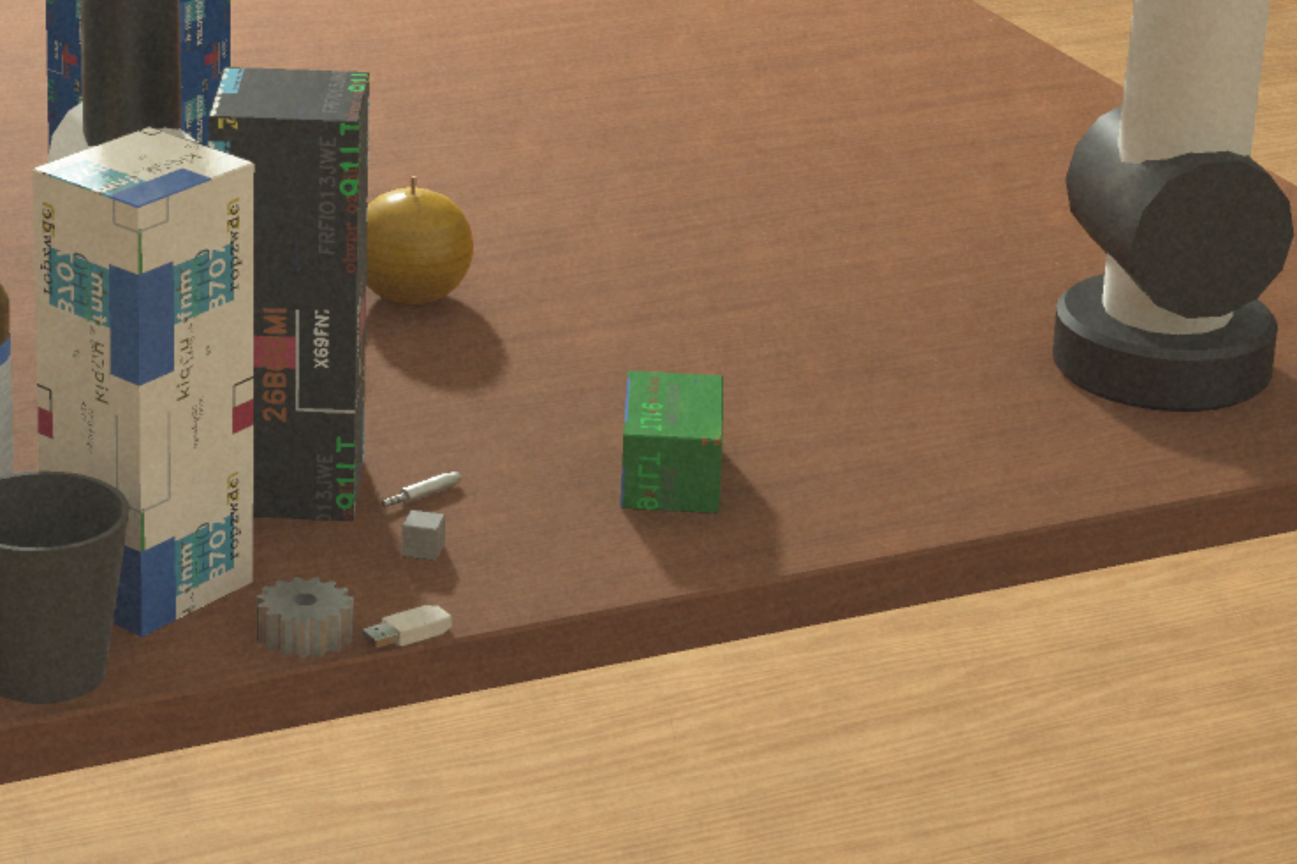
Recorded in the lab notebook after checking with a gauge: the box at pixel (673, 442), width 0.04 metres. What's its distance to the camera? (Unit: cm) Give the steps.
Real size = 4.0 cm (as stated)
Edges: (623, 439), (721, 444)
Size in pixels = sqrt((721 - 623)**2 + (444 - 439)**2) = 98 px
Focal length ~ 3710 px
Depth = focal length * real size / size in pixels = 3710 * 4.0 / 98 = 151.4 cm
